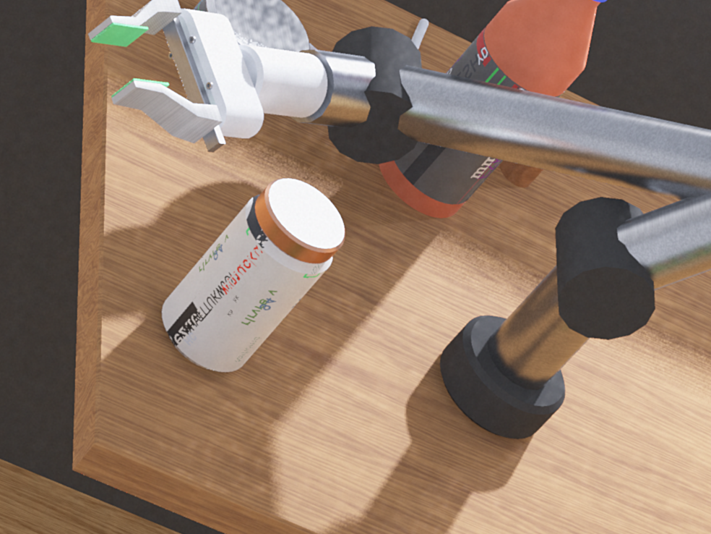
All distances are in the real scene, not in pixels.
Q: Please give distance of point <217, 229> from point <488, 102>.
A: Somewhere around 0.6ft.
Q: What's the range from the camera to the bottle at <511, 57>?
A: I'd say 8.4ft.
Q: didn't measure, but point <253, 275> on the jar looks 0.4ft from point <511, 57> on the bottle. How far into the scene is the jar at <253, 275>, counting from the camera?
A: 7.7ft or so.
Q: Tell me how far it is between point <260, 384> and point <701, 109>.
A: 3.1ft
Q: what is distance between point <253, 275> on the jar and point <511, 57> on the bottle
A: My estimate is 1ft.
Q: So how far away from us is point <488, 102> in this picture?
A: It's about 8.2ft away.
